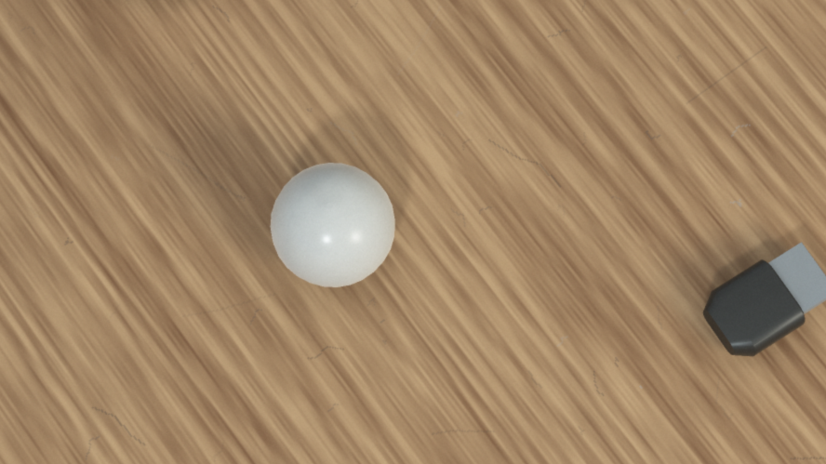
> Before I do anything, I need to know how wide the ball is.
1.6 in
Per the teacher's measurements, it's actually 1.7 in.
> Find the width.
1.7 in
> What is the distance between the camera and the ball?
27.6 in
